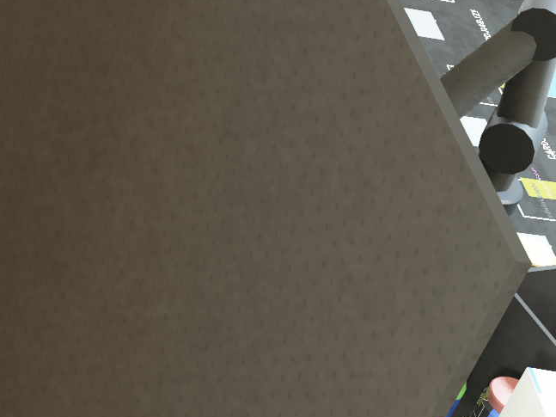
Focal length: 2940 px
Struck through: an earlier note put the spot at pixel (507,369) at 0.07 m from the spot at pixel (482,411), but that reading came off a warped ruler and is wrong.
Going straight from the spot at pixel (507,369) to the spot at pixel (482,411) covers 0.12 m.
